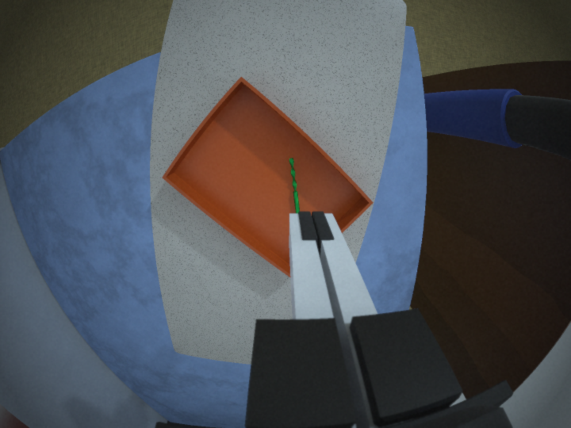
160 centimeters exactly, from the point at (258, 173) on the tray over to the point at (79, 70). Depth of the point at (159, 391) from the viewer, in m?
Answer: 0.442 m.
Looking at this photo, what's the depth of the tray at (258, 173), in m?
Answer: 0.252 m.
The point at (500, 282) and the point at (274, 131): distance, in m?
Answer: 0.635 m.
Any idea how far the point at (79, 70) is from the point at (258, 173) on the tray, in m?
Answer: 1.6 m.
